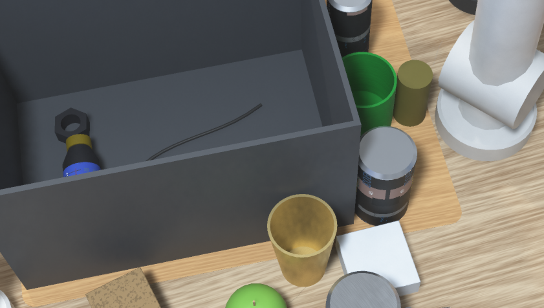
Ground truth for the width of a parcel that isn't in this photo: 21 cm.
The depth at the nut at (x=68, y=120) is 118 cm.
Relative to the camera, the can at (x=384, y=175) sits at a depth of 100.1 cm.
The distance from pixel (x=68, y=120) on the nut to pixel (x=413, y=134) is 42.3 cm.
